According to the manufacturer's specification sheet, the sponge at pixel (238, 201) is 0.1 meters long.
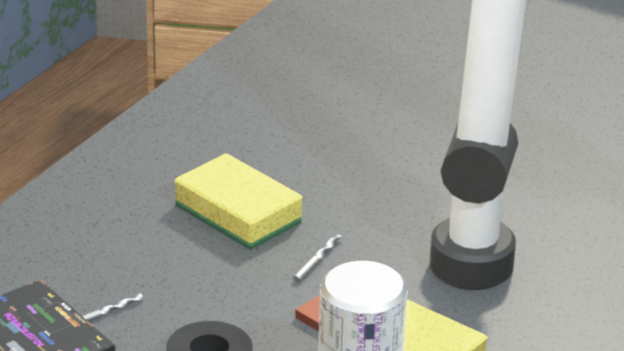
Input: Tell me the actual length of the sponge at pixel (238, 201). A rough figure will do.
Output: 0.1 meters
